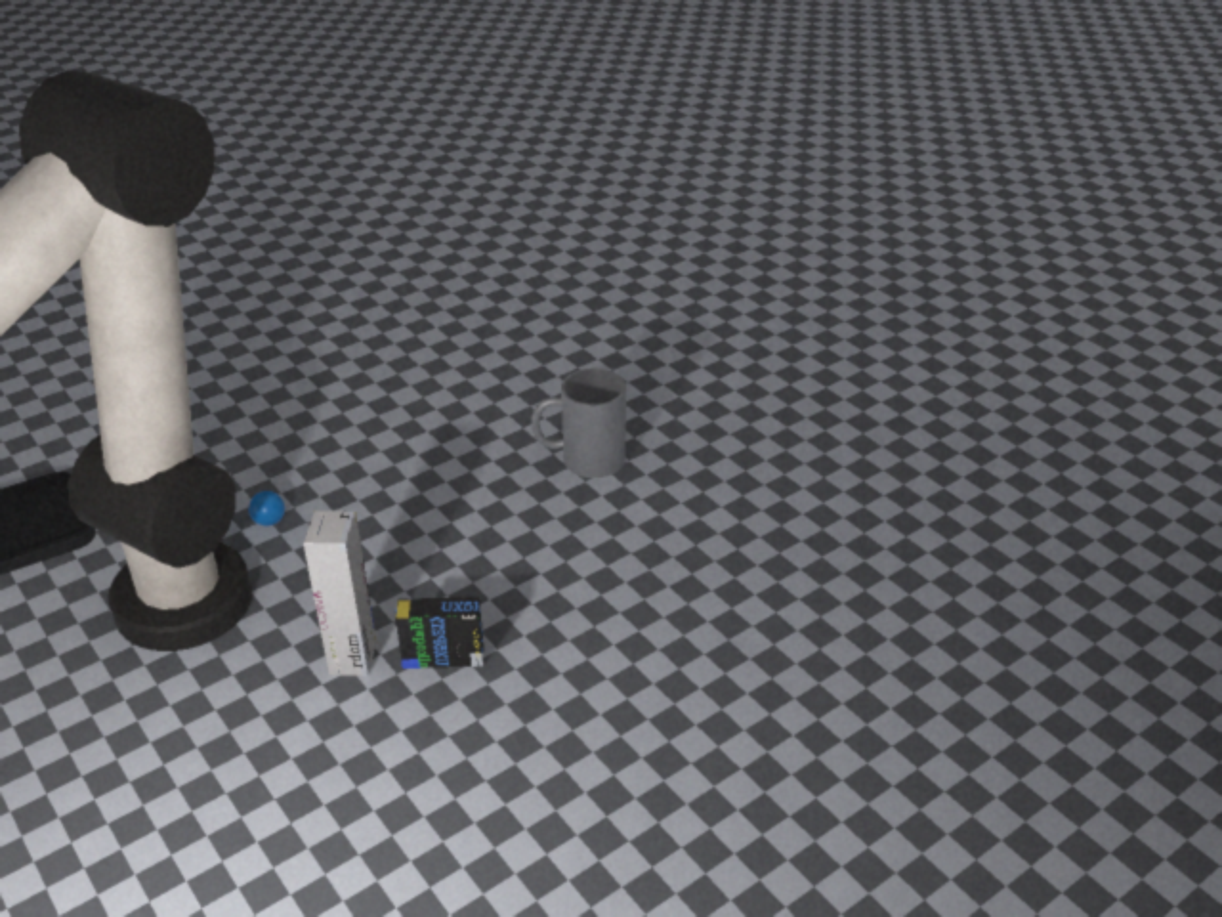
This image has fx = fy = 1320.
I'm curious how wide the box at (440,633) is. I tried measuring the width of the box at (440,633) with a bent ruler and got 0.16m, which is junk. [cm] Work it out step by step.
Depth ≈ 129.1 cm
Opposite edges: (398, 634), (482, 631)
Apparent size = sqrt((482 - 398)^2 + (634 - 631)^2) = 84 px
Actual size = depth * apparent size / focal length = 129.1 * 84 / 1320 = 8.2 cm
